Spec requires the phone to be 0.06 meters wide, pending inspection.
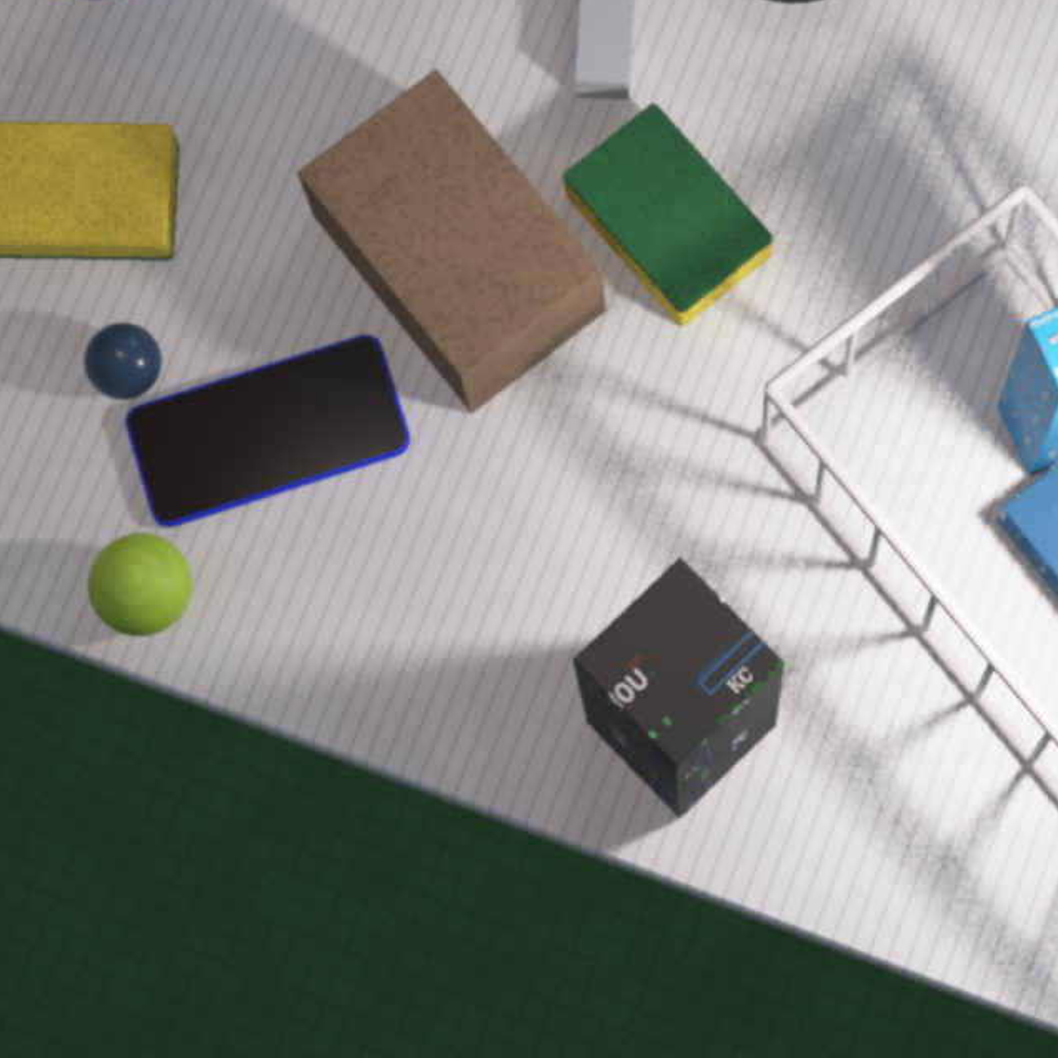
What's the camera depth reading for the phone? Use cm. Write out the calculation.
Real size: about 7.2 cm
Edge pixels: (247, 370), (286, 490)
Size in the image = sqrt((286 - 247)^2 + (490 - 370)^2) = 126 px
Focal length: about 3450 px
Depth = focal length * real size / size in the image = 3450 * 7.2 / 126 = 197.1 cm
